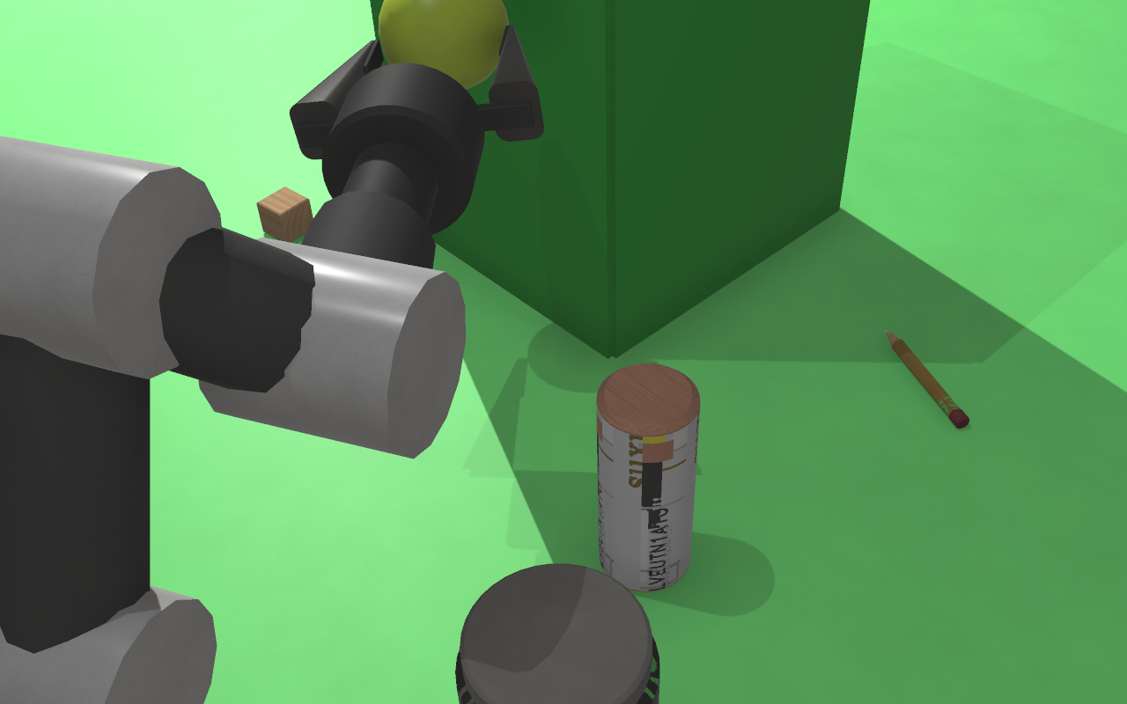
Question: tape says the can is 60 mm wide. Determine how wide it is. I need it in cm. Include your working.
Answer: Physical span = 6.0 cm (your figure)
So the width is 6.0 cm.
